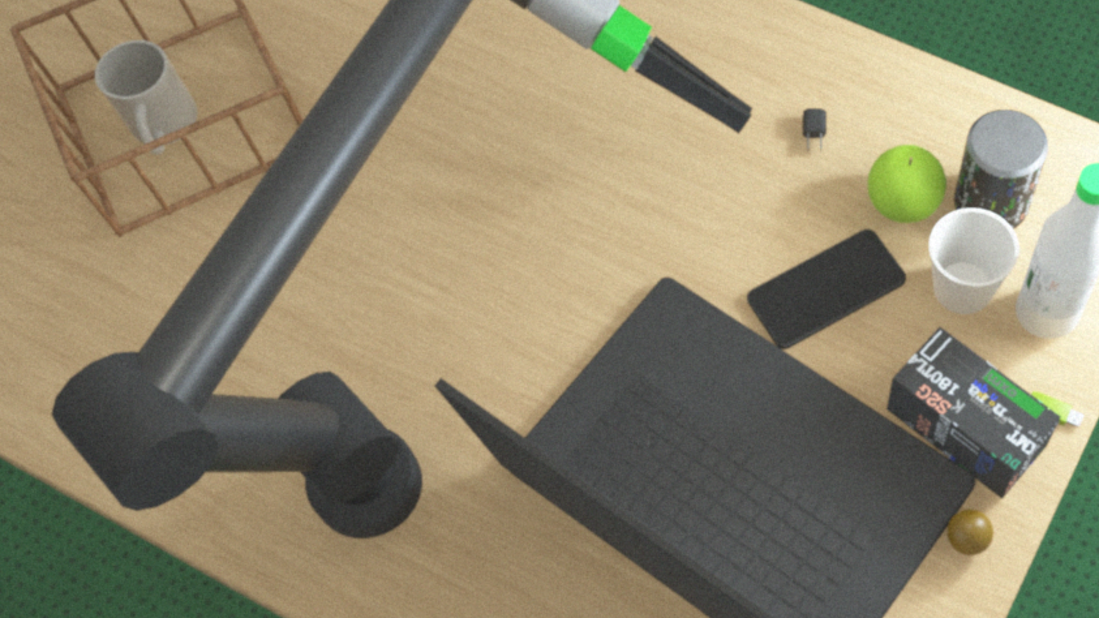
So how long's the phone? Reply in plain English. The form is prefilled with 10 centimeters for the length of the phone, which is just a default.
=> The longest visible dimension of the phone is 14 centimeters.
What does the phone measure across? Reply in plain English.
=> The phone measures 7 centimeters across.
